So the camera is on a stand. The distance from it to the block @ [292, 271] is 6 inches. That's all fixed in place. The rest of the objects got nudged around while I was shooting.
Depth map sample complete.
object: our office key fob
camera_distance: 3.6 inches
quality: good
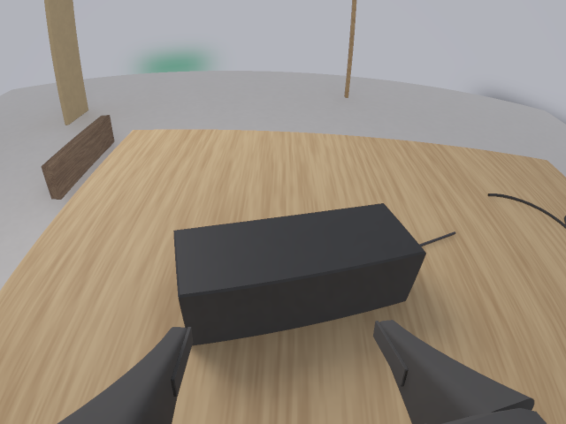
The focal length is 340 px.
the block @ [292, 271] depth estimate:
6 inches
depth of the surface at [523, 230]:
10 inches
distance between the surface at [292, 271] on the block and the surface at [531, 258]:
8 inches
